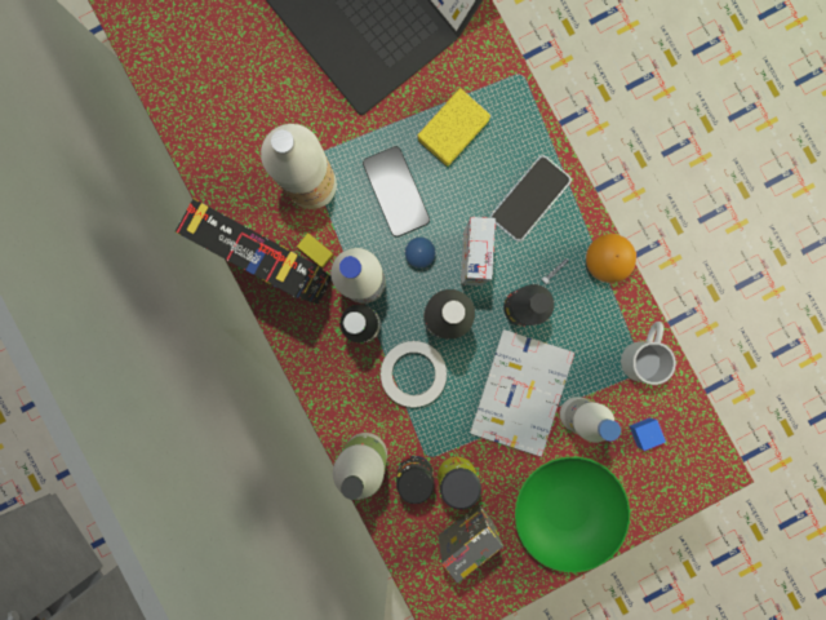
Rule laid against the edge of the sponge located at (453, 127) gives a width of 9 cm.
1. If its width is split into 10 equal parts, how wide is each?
0.9 cm.
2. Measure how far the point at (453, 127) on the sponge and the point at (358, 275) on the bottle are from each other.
50.7 cm.
